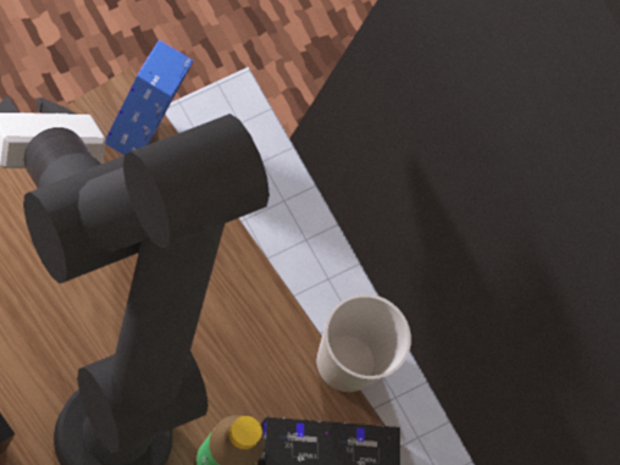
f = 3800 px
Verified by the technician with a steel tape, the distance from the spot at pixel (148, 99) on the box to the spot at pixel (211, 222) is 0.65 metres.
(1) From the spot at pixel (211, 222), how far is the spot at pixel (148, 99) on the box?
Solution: 0.65 metres
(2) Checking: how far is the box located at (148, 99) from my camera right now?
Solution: 4.56 metres
